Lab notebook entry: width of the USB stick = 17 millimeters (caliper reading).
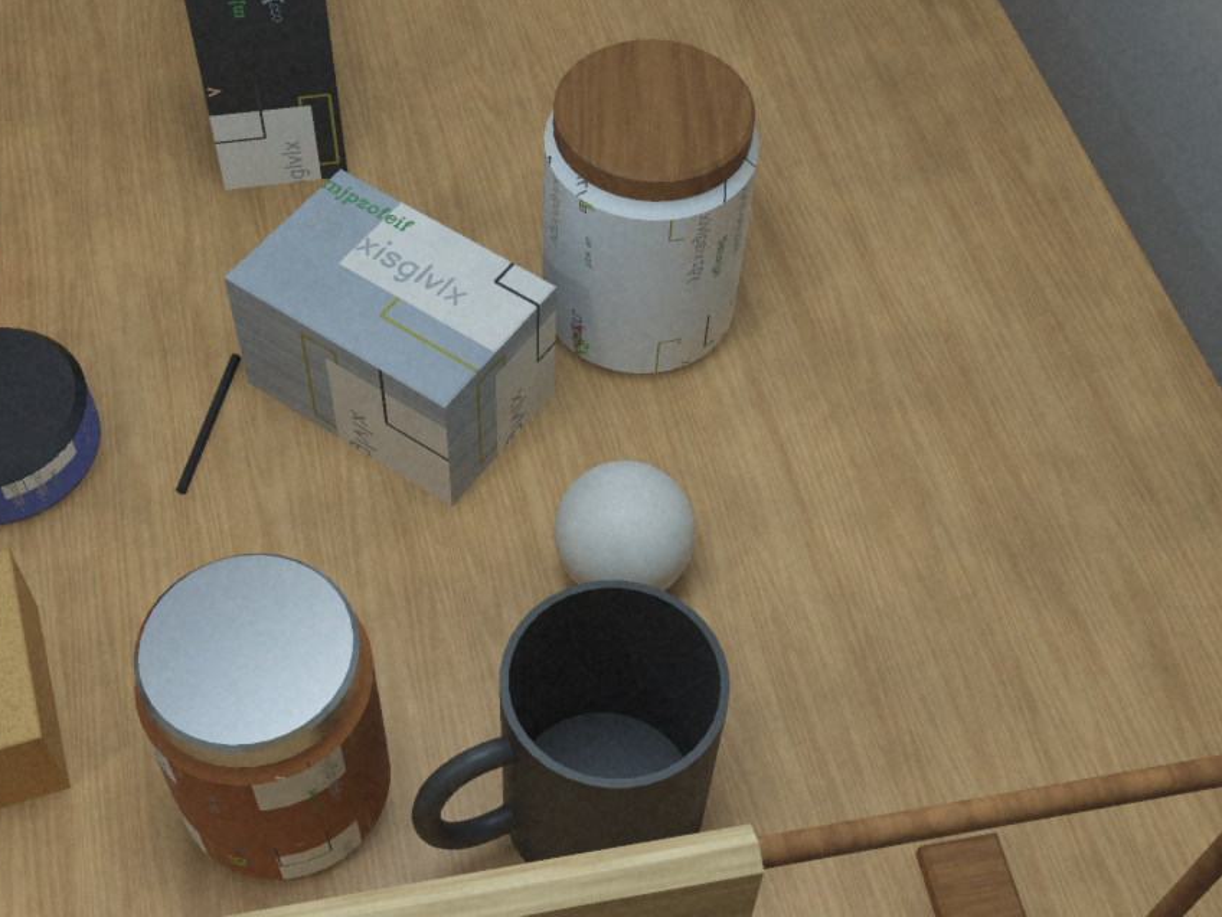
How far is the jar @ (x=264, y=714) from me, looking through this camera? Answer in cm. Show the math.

Physical size ~ 7.6 cm
Endpoints: (146, 736), (378, 697)
Apparent size = sqrt((378 - 146)**2 + (736 - 697)**2) = 235 px
Focal length ~ 1650 px
Distance = focal length * physical size / apparent size = 1650 * 7.6 / 235 = 53.4 cm
